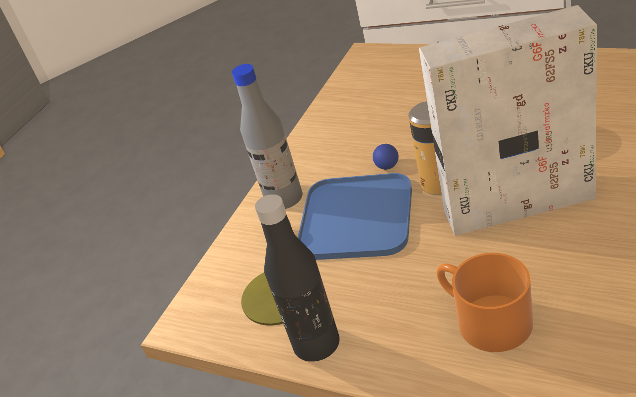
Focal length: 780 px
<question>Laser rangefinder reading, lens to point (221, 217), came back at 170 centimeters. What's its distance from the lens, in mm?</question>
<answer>1700 mm.</answer>
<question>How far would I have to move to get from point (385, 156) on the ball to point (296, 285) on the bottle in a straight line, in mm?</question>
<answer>276 mm.</answer>
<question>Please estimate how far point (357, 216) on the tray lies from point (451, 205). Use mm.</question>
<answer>118 mm.</answer>
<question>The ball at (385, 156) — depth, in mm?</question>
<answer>873 mm.</answer>
